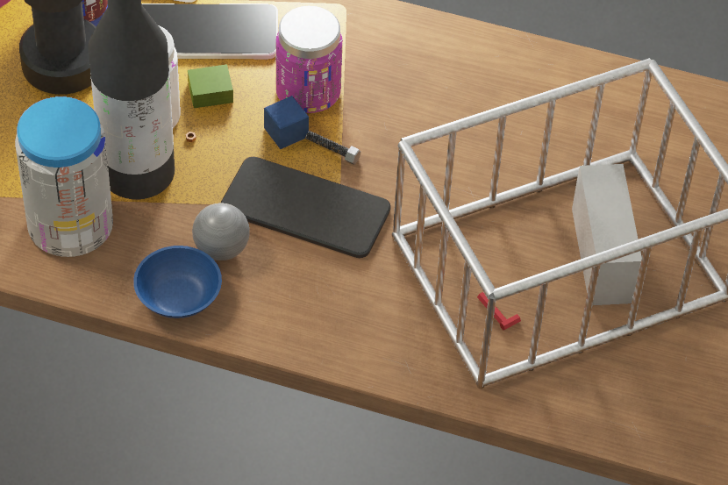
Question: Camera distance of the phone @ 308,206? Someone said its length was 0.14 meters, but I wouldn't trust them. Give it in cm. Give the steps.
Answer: True size ≈ 16.1 cm
Opposite edges: (232, 182), (380, 231)
Size in pixels = √((380 - 232)² + (231 - 182)²) = 156 px
Focal length ≈ 2190 px
Depth = focal length × true size / size in pixels = 2190 × 16.1 / 156 = 226.0 cm
